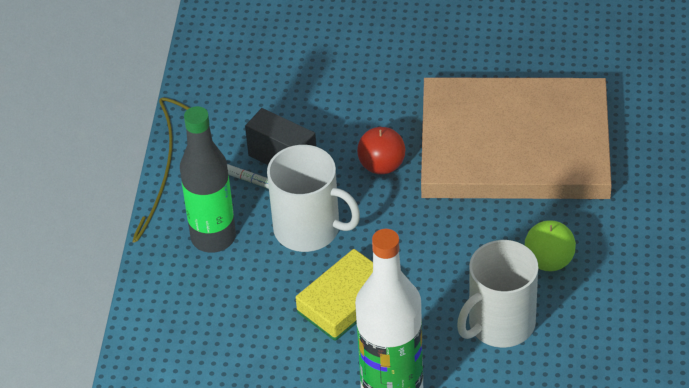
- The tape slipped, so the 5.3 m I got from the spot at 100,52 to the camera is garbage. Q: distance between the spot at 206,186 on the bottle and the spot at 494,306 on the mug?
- About 0.39 m apart.
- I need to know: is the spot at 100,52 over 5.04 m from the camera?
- no
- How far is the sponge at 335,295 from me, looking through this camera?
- Somewhere near 2.6 m.
